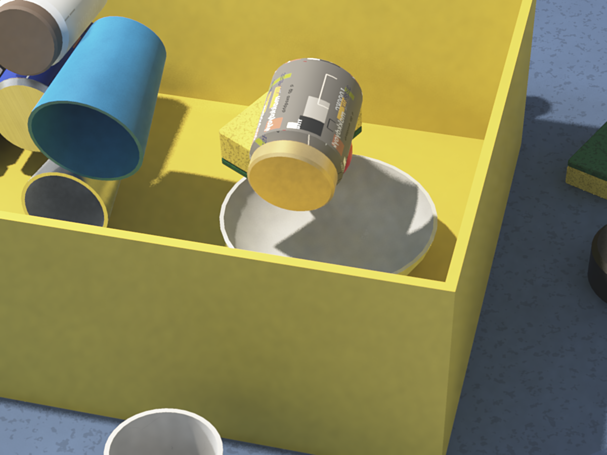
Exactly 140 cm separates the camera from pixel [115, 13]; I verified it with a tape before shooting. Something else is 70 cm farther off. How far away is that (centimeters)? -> 210 cm.
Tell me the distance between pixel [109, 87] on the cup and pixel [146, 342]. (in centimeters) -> About 20.8 cm.
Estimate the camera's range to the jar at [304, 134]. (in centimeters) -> About 110.3 cm.
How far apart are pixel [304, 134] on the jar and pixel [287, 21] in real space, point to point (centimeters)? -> About 28.2 cm.
